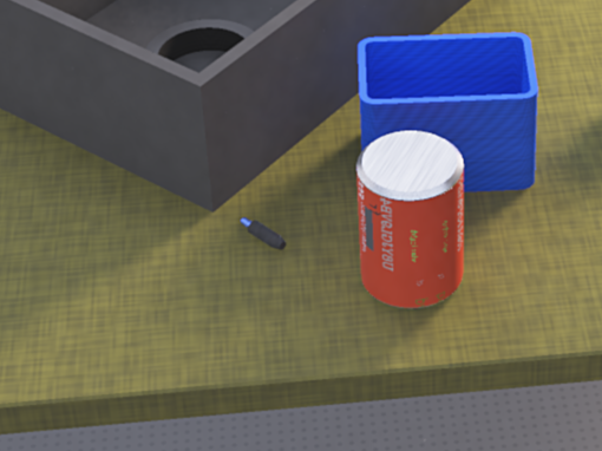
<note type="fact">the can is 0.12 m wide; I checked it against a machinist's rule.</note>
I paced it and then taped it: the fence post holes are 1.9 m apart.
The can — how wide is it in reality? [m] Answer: 0.12 m
